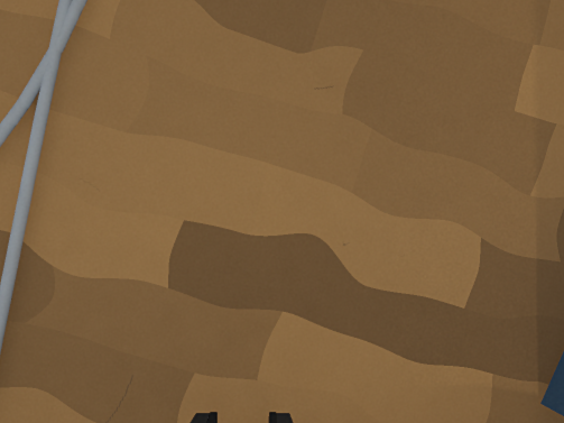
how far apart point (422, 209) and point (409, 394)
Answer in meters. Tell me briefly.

roughly 0.053 m

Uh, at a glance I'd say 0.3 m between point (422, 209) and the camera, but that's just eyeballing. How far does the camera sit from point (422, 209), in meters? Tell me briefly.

Around 0.152 m.

